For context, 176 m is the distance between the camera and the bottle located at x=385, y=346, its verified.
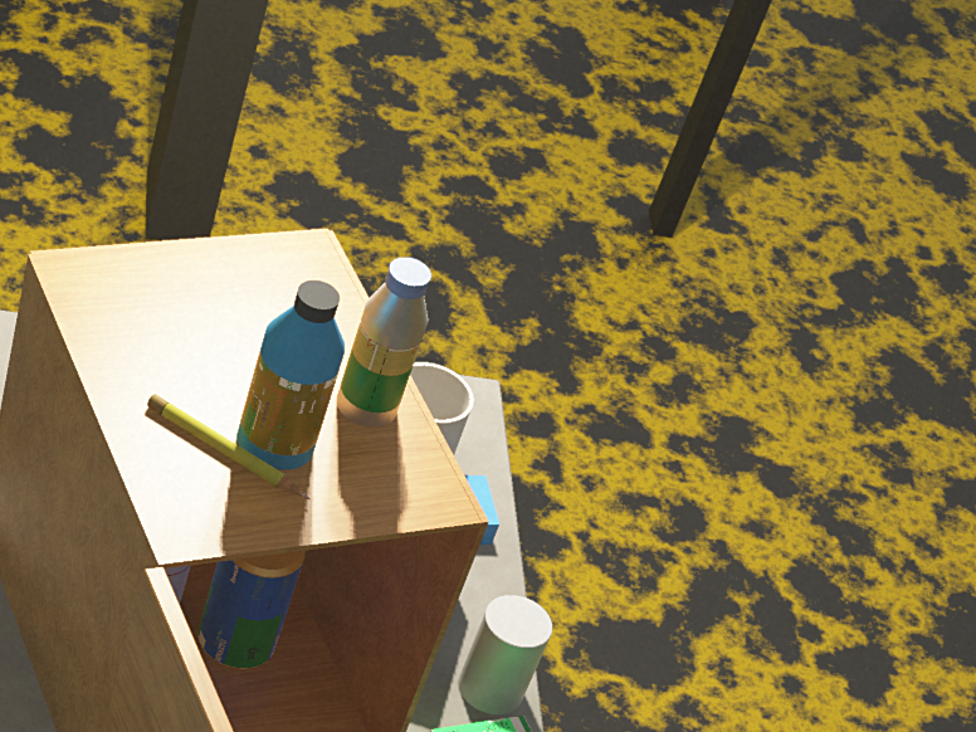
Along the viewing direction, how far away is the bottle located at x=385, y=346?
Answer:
About 176 centimetres, going by the photo. Is 176 m a typo?
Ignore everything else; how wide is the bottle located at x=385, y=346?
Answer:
Roughly 5 centimetres.
